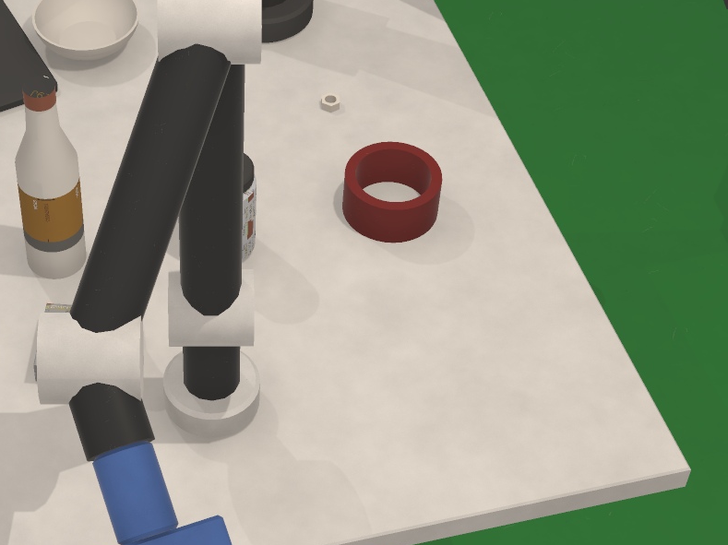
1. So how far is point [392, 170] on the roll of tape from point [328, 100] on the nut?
They're about 0.5 feet apart.
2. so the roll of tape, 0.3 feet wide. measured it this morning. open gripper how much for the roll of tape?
0.3 feet wide.
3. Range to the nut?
The camera is 5.8 feet from the nut.
